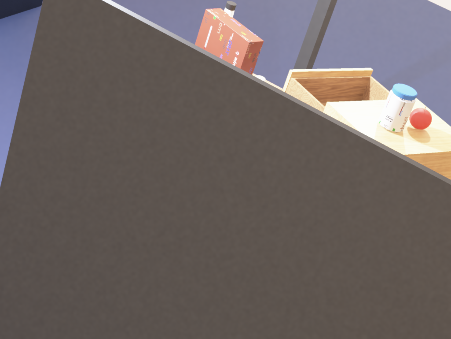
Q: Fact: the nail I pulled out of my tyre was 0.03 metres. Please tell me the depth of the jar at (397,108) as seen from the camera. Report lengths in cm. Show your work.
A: Real span ≈ 12.9 cm
Endpoints: (388, 130), (407, 85)
Apparent span = √((407 - 388)² + (130 - 85)²) = 49 px
Focal length ≈ 1150 px
Distance = focal length · real span / apparent span = 1150 · 12.9 / 49 = 302.8 cm
